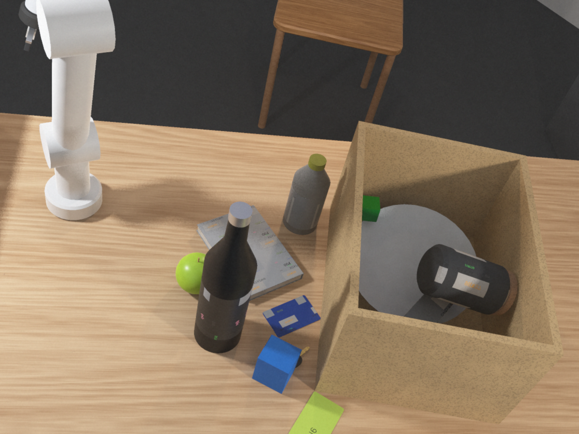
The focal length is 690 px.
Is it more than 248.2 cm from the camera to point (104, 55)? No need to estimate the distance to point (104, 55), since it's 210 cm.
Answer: no
